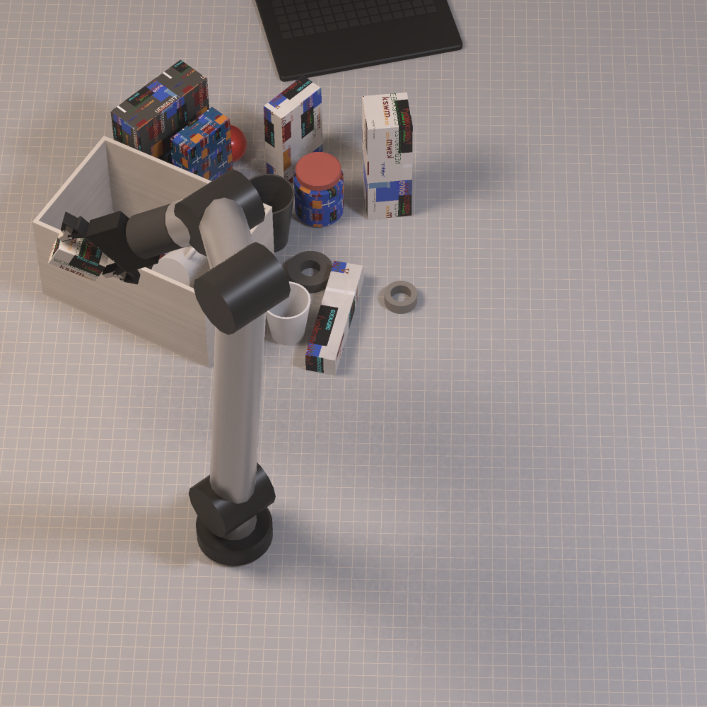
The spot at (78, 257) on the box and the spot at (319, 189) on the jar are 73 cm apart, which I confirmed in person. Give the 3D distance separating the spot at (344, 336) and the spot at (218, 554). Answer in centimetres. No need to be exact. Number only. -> 57
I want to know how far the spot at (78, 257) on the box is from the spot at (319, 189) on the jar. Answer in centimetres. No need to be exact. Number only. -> 73
